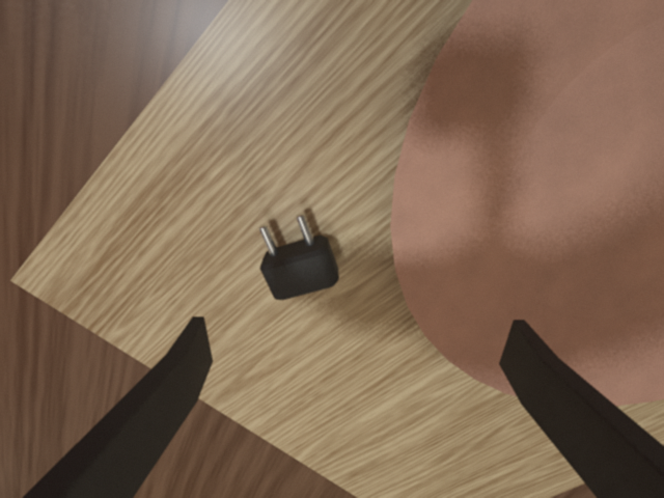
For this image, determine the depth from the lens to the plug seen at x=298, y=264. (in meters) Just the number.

0.17

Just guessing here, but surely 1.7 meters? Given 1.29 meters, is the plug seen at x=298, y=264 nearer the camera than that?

Yes.

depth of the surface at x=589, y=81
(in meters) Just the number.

0.15

